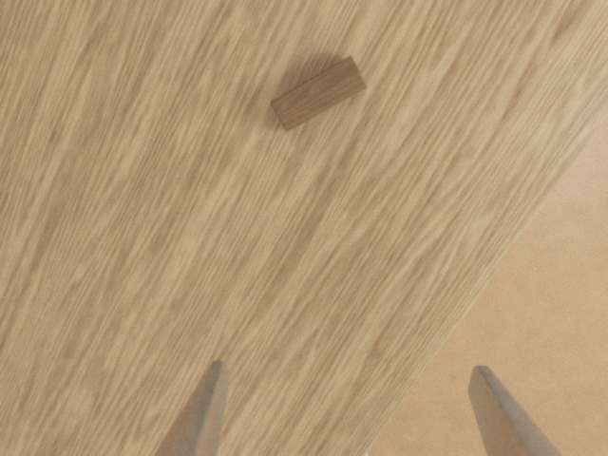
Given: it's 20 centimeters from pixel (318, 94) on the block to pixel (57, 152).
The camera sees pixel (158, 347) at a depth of 40 centimeters.
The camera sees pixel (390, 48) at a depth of 33.4 centimeters.
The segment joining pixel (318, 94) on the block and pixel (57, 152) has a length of 20 centimeters.
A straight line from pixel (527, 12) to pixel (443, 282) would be 20 centimeters long.
